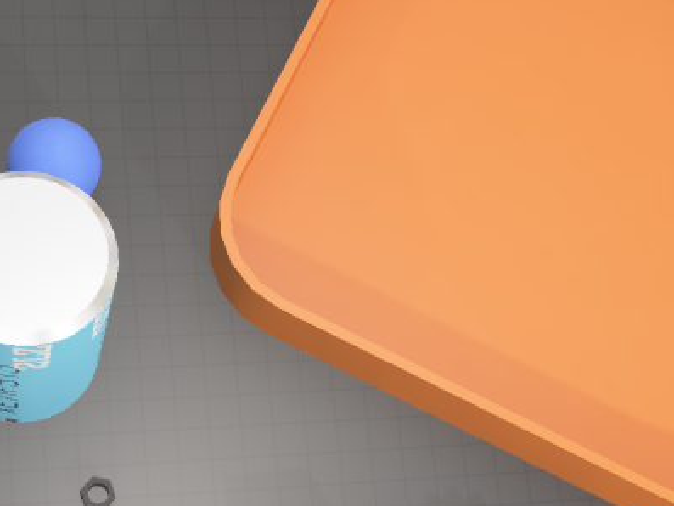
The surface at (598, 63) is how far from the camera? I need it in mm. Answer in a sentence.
The surface at (598, 63) sits about 780 mm away.
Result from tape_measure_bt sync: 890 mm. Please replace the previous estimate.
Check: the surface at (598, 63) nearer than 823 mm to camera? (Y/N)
N
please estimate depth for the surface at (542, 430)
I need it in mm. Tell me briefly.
769 mm from the camera.
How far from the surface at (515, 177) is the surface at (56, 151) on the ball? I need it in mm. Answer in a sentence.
It comes to 247 mm.
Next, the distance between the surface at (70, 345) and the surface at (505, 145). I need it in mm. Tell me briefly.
302 mm
